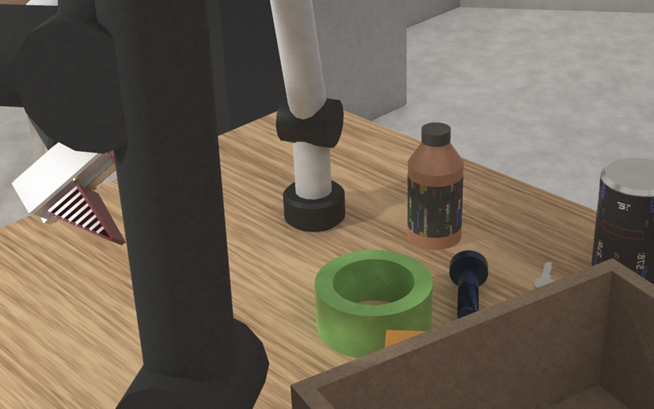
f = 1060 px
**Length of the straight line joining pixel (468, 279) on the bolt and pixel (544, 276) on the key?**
Pixel (468, 279) on the bolt and pixel (544, 276) on the key are 9.5 centimeters apart.

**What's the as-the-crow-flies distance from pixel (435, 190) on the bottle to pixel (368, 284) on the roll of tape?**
As the crow flies, pixel (435, 190) on the bottle to pixel (368, 284) on the roll of tape is 12.6 centimeters.

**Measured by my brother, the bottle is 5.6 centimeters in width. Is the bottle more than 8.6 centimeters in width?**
Nope

